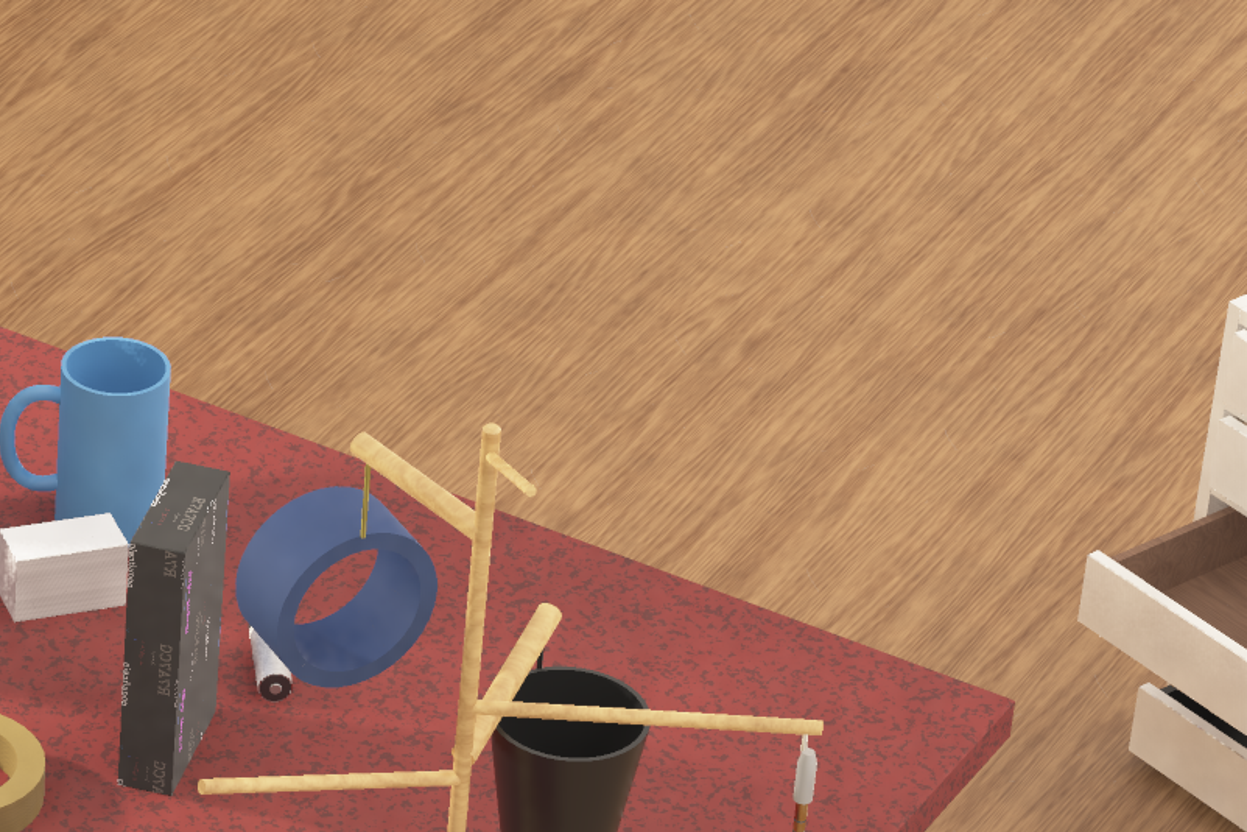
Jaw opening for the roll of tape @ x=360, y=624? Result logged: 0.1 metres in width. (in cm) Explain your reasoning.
Physical size ≈ 10.0 cm (as stated)
Answer: 10.0 cm
